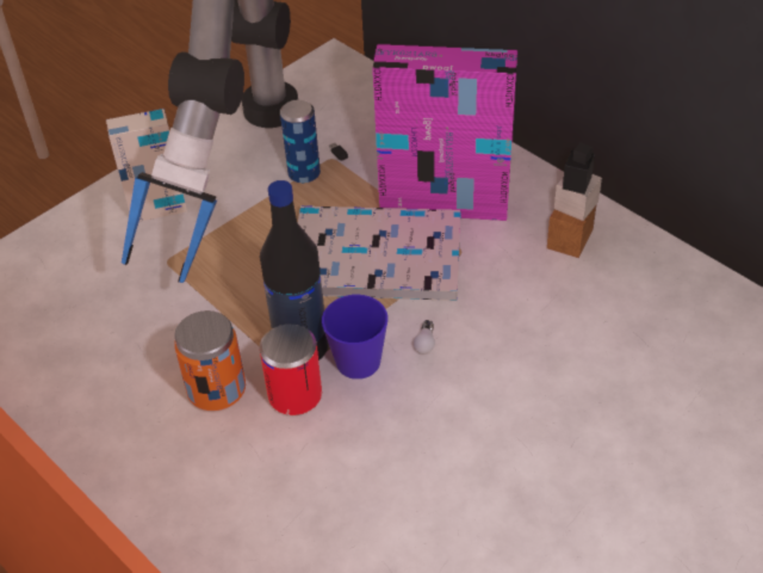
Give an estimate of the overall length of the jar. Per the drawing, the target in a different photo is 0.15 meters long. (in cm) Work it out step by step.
Depth ≈ 152.9 cm
Endpoints: (197, 312), (223, 409)
Size in the image = √((223 - 197)² + (409 - 312)²) = 100 px
Focal length ≈ 1160 px
Real size = depth × size in the image / focal length = 152.9 × 100 / 1160 = 13.2 cm
